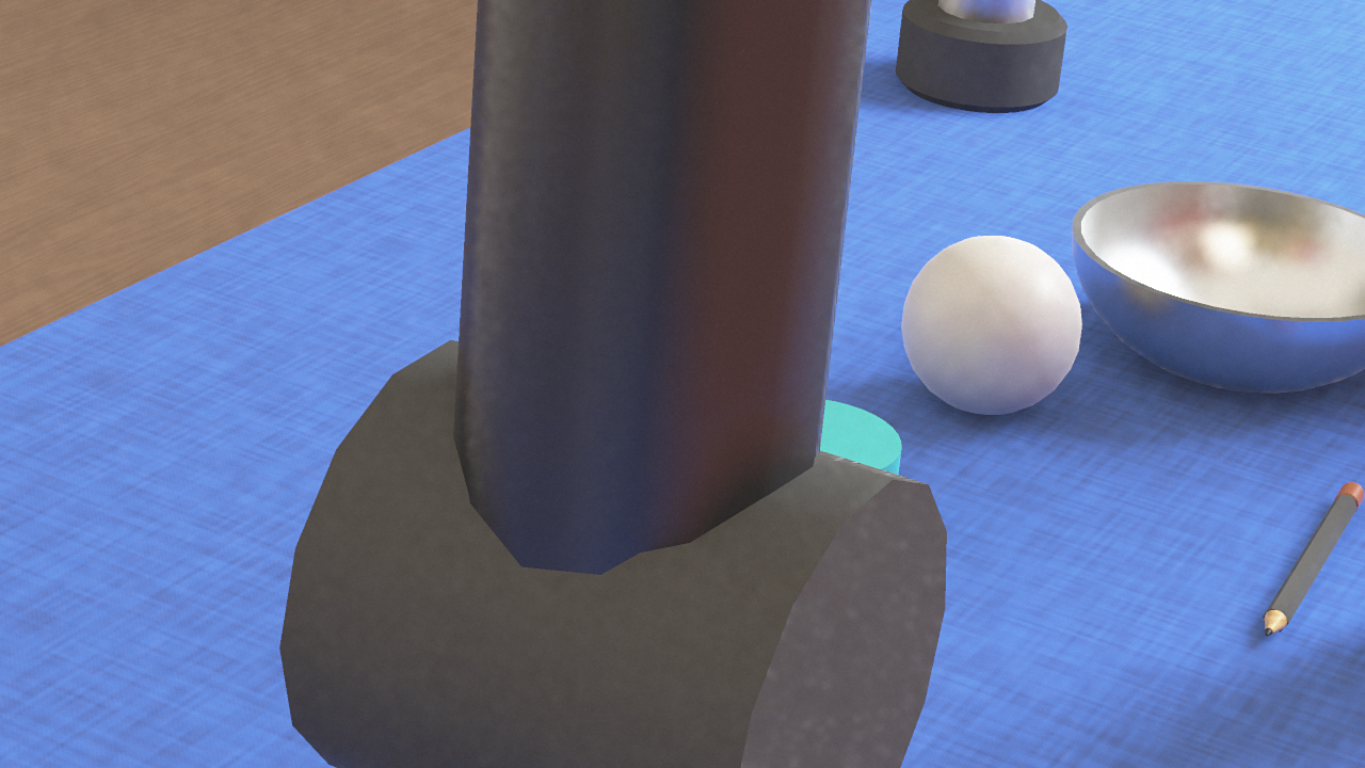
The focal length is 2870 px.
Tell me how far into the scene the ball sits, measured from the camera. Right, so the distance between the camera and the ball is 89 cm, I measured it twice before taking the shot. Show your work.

Distance ≈ 89.0 cm (as stated)
So the depth is 89.0 cm.
